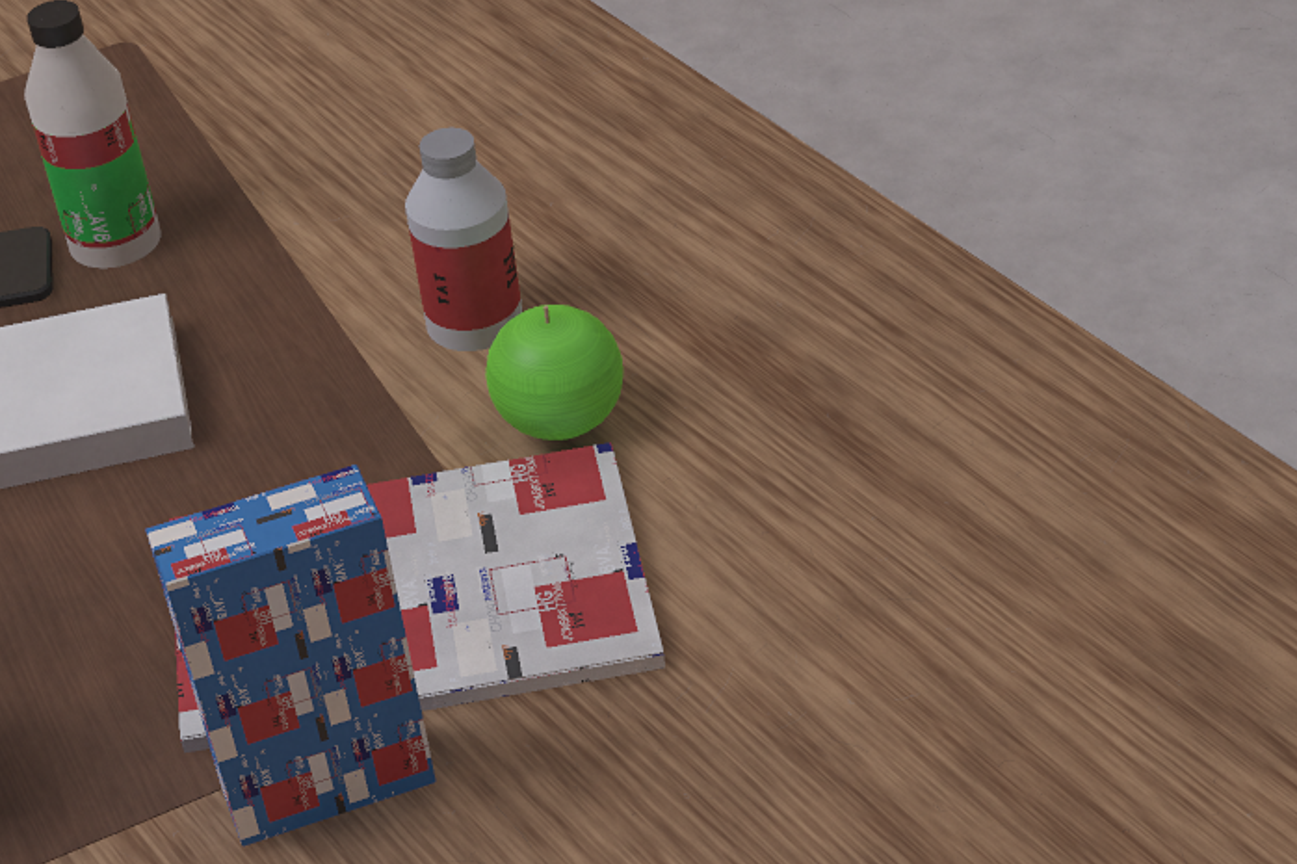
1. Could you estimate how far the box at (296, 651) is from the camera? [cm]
113
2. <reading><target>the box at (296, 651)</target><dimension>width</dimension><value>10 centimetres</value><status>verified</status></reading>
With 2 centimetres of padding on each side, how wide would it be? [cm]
14
